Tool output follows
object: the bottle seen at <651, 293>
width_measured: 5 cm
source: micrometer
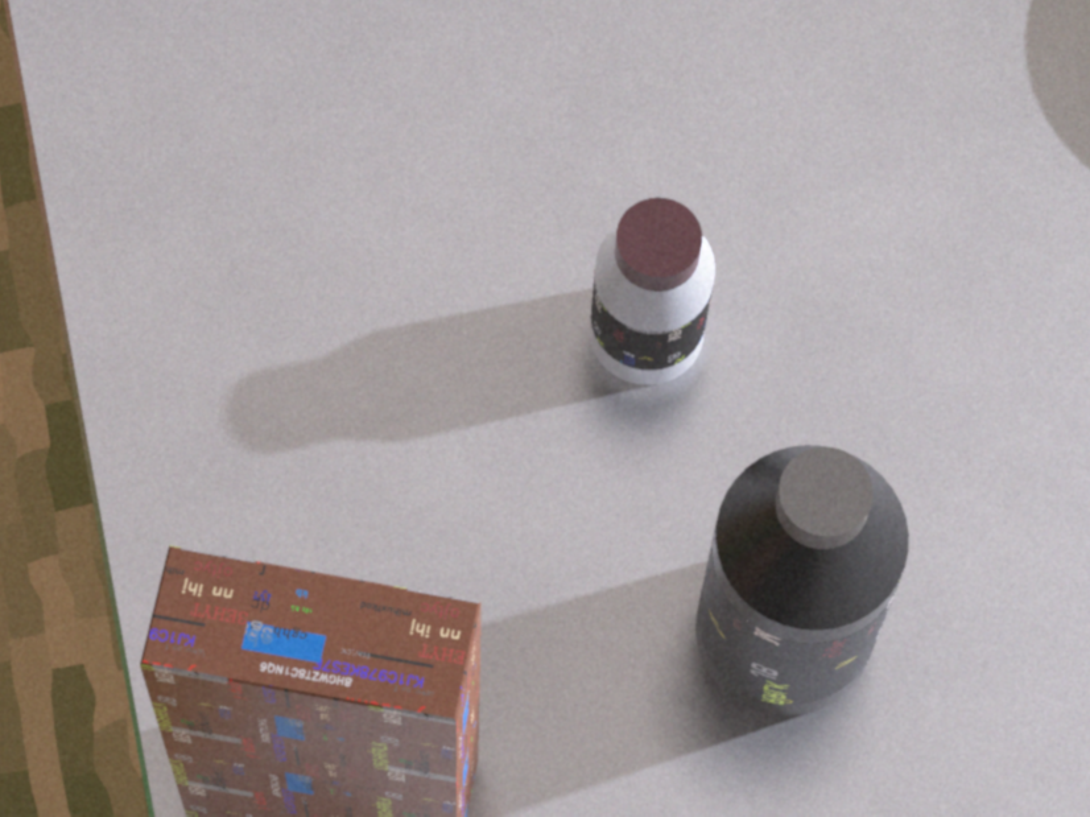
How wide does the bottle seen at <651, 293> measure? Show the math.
True span = 5.0 cm (given)
No estimate is needed, so the answer is 5.0 cm.
